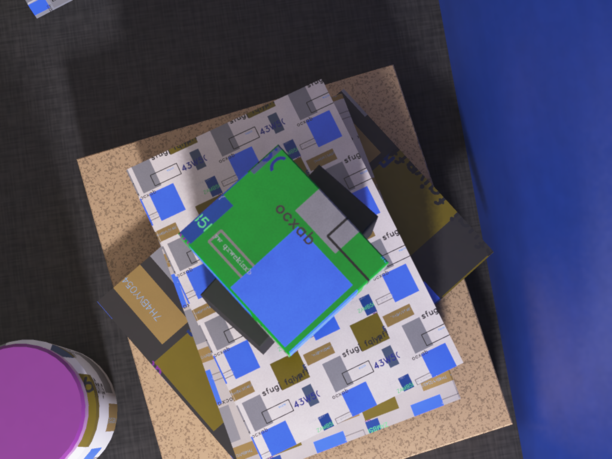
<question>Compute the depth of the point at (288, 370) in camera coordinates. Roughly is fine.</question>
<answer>That's 71 cm.</answer>
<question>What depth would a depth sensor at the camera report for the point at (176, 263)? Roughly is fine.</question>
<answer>I'd estimate 72 cm.</answer>
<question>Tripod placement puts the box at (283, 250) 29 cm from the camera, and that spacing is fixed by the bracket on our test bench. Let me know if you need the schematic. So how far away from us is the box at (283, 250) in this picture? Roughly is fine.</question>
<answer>From what you told me, 29 cm.</answer>
